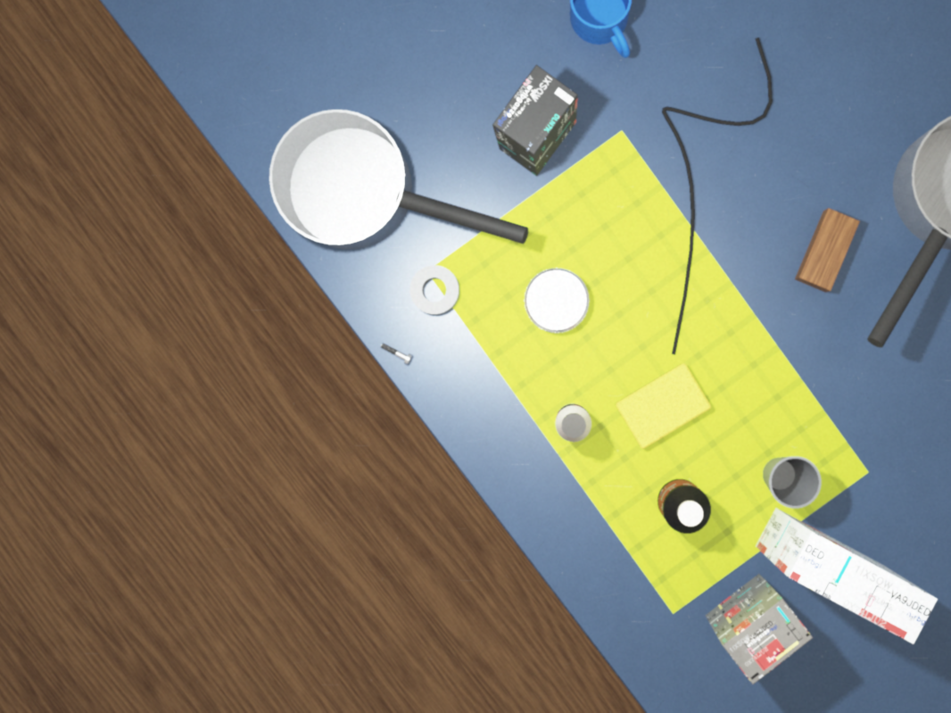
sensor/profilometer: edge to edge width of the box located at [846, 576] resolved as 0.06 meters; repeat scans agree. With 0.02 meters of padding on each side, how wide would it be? 0.1 meters.
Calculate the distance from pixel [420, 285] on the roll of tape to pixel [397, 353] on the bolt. 0.09 meters.
